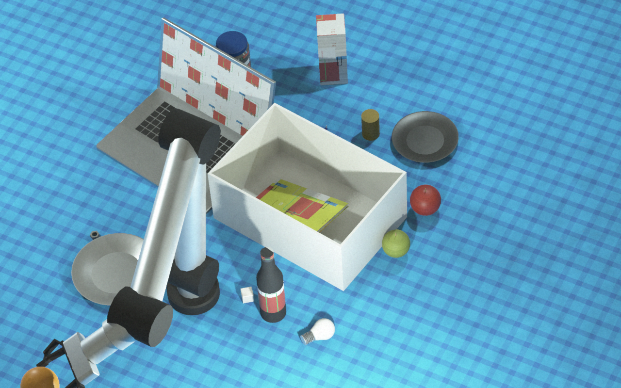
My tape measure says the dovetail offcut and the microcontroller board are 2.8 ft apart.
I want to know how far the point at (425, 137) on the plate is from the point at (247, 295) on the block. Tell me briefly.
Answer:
Close to 2.1 ft.
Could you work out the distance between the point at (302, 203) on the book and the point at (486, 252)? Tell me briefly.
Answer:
approx 1.5 ft
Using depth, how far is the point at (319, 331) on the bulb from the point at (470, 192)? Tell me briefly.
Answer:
approx 1.8 ft
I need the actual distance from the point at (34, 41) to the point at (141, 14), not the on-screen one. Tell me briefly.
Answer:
My estimate is 0.9 ft.
